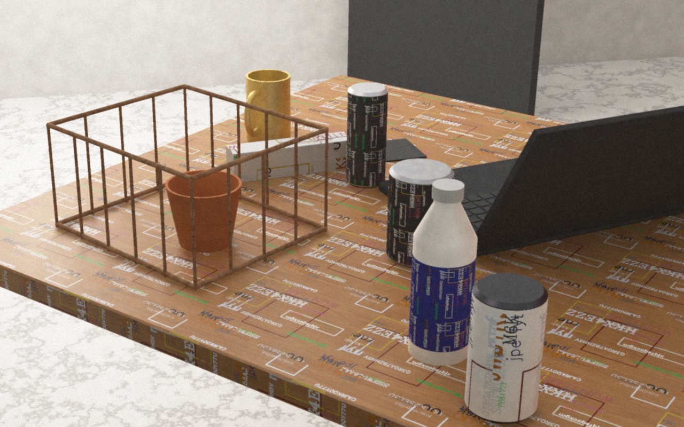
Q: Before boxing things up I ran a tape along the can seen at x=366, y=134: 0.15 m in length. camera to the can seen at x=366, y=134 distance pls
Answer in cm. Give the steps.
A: Actual size ≈ 15.0 cm, as given
Endpoints: (365, 188), (368, 83)
Size in the image = √((368 - 365)² + (188 - 83)²) = 105 px
Focal length ≈ 1130 px
Depth = focal length · actual size / size in the image = 1130 · 15.0 / 105 = 161.4 cm
